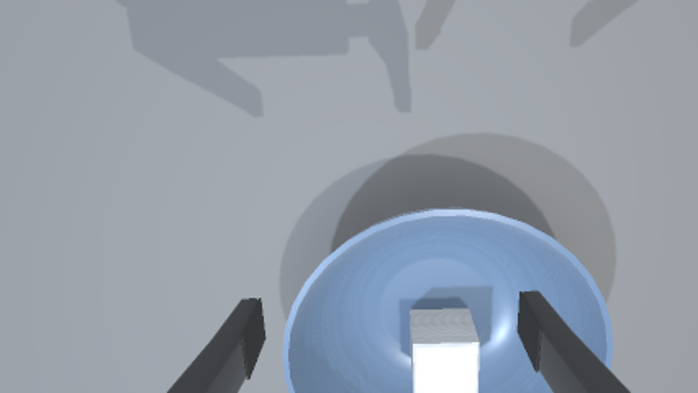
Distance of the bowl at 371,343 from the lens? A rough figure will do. 28 cm
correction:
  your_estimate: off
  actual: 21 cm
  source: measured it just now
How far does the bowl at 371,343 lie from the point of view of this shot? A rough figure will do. 21 cm
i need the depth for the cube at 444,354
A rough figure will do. 18 cm
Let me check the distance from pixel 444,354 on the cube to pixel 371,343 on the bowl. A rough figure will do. 4 cm
